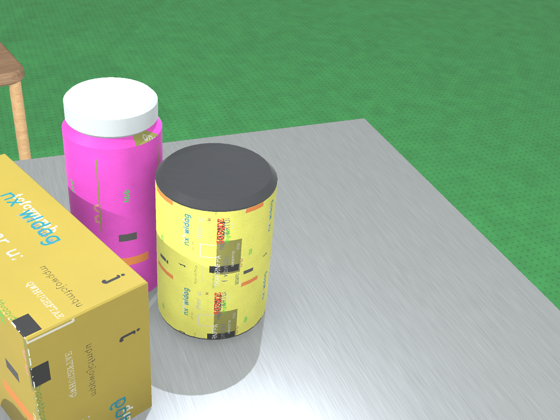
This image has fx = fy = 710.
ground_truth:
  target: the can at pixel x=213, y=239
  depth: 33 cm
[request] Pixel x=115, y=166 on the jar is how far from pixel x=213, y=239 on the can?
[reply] It comes to 5.8 cm.
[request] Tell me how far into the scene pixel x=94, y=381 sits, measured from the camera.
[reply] It's 29.5 cm away.
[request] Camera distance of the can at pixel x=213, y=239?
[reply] The depth is 33 cm.
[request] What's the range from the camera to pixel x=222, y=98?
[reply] 210.7 cm.
